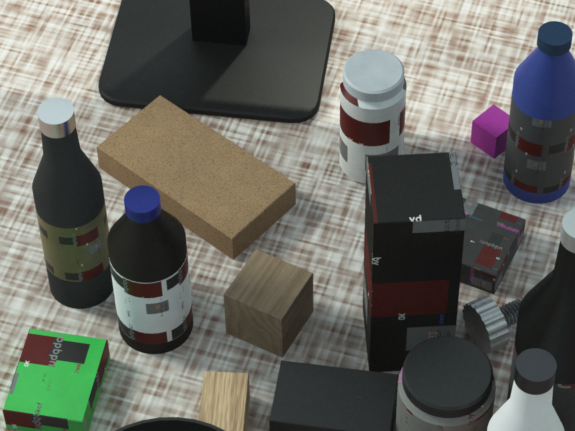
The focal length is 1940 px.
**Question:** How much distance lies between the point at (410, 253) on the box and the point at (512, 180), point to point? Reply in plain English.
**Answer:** approx 0.27 meters

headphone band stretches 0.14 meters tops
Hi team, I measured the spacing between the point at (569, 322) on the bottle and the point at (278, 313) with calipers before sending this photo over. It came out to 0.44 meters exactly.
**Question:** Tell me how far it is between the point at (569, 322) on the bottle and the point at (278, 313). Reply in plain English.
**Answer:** It's 0.44 meters, as stated.

